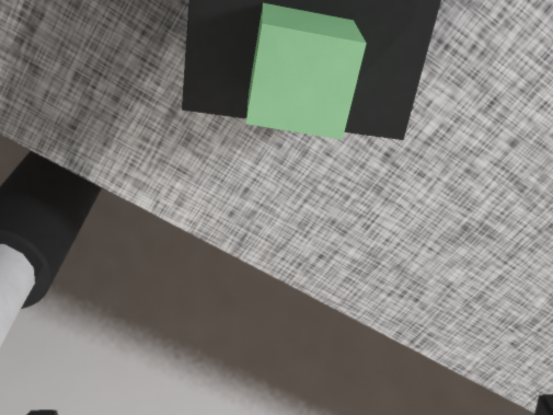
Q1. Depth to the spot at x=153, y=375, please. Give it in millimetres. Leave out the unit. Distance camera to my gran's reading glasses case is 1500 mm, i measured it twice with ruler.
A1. 794

